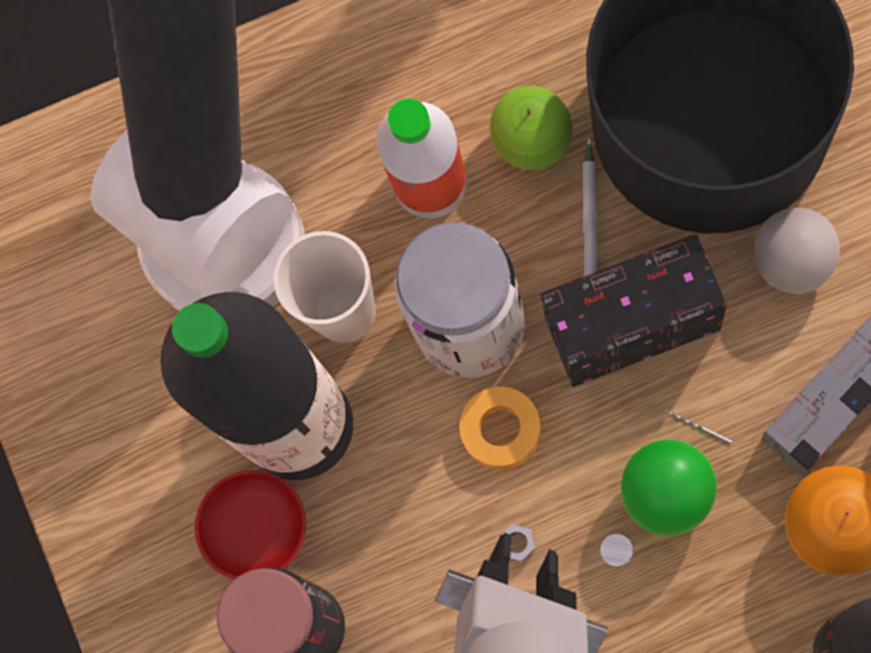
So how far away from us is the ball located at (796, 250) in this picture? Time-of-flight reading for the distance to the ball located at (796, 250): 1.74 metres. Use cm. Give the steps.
Depth = 174.0 cm (as stated)
No estimate is needed, so the answer is 174.0 cm.
